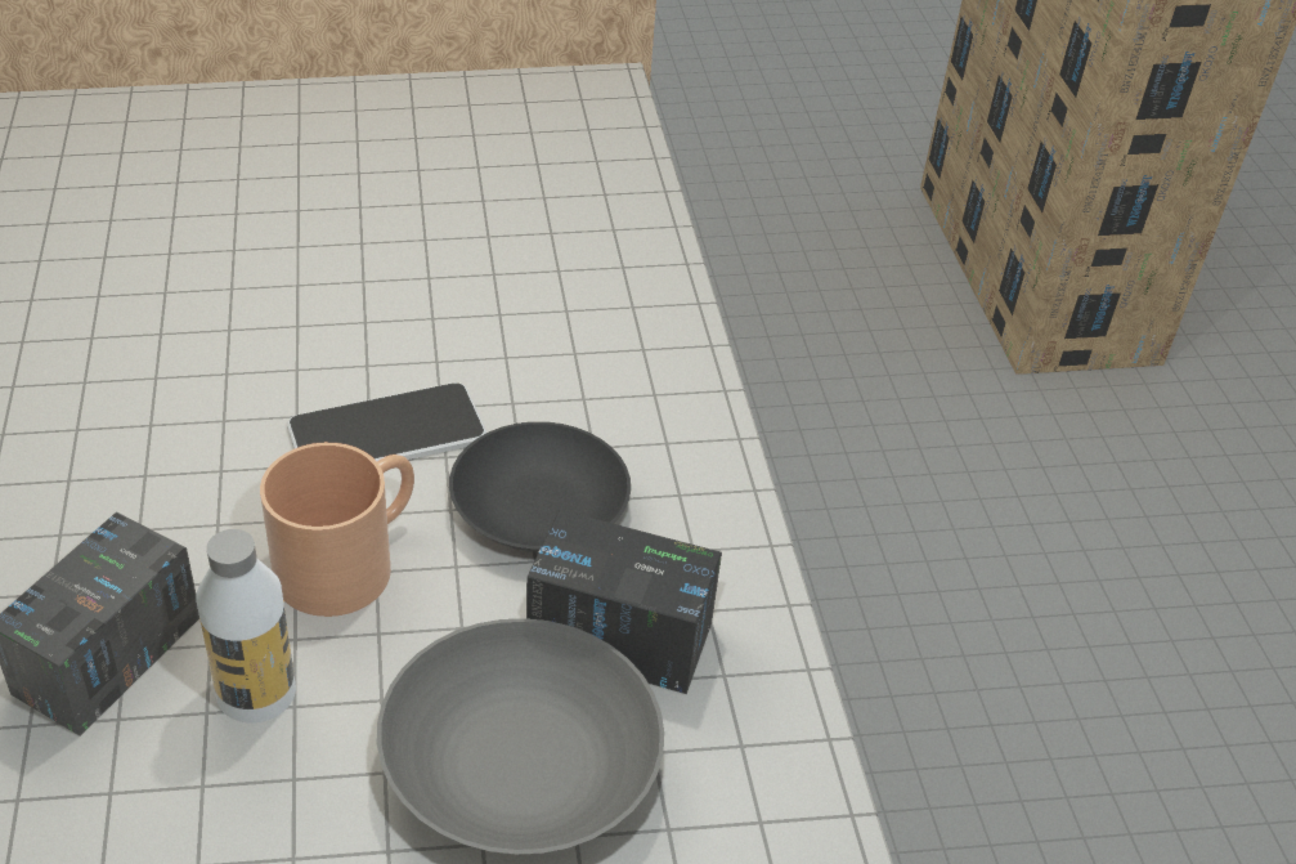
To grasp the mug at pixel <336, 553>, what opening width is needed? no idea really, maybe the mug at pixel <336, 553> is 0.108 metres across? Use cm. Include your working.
Depth: about 107.4 cm
Edge pixels: (264, 516), (388, 541)
Size in the image = sqrt((388 - 264)^2 + (541 - 516)^2) = 126 px
Focal length: about 1540 px
True size = depth * size in the image / focal length = 107.4 * 126 / 1540 = 8.8 cm
